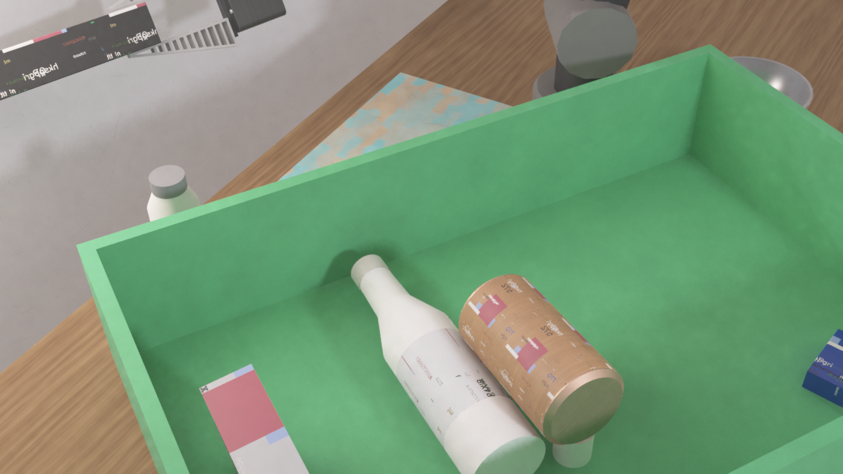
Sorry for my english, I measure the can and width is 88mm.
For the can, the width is 88mm.
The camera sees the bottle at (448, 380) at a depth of 987mm.
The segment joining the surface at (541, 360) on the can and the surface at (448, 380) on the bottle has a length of 107mm.
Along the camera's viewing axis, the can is 928mm out.
